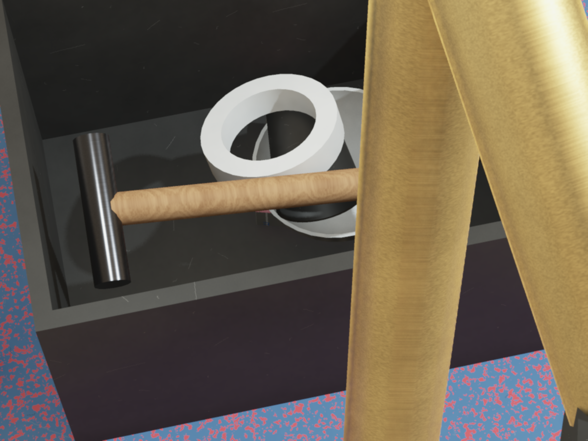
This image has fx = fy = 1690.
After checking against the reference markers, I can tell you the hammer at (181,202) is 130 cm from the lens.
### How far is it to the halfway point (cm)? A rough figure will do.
65 cm

